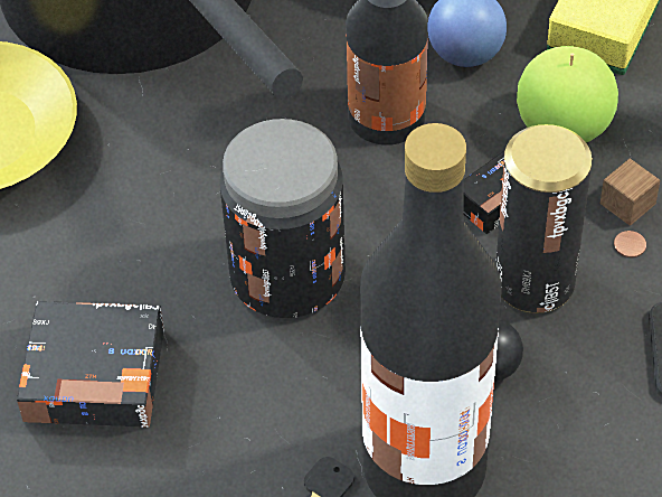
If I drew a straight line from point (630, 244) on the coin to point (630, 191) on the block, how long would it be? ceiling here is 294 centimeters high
roughly 3.5 centimeters
